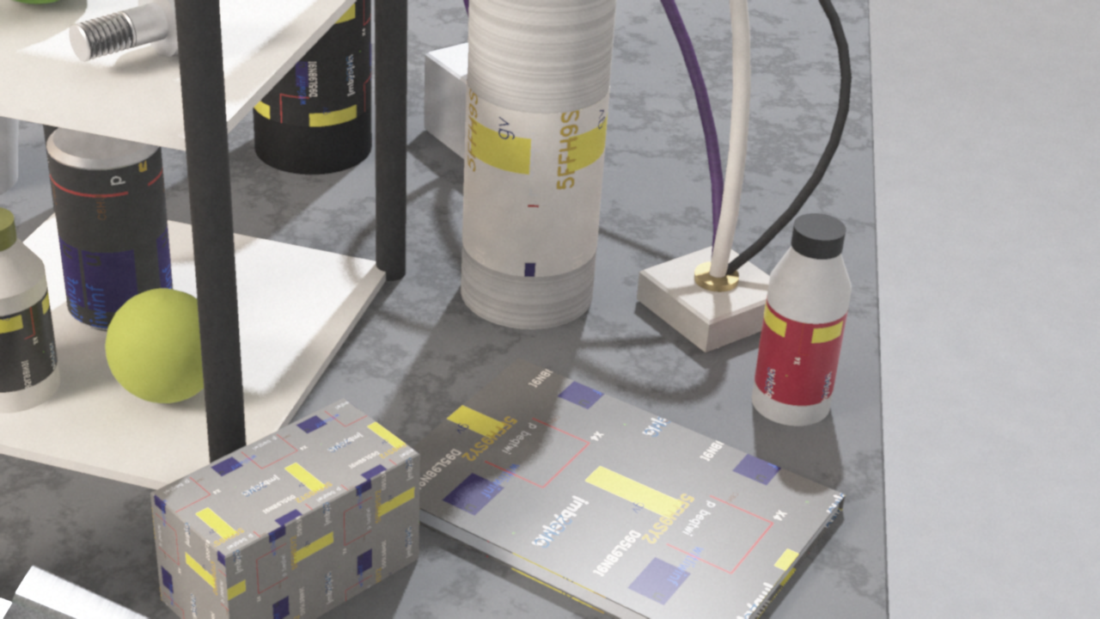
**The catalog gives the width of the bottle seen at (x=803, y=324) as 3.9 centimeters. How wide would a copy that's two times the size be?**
7.8 centimeters

